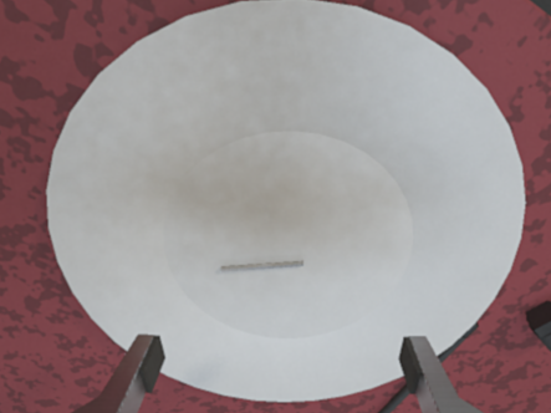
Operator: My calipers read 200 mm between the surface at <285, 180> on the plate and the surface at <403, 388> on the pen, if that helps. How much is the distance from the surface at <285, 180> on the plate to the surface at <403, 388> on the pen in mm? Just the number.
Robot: 200
